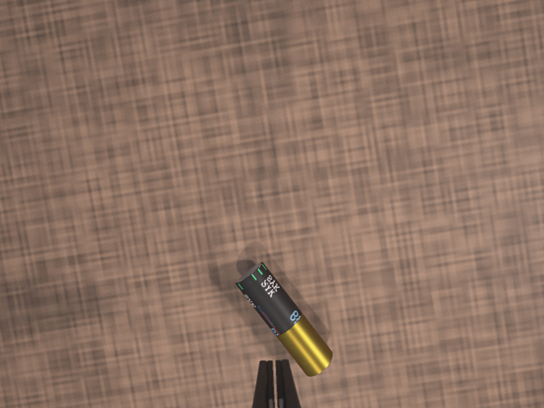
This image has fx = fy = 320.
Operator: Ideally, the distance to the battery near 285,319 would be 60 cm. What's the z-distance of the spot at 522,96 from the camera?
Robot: Close to 19.9 cm.
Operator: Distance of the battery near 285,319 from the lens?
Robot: 18.6 cm or so.
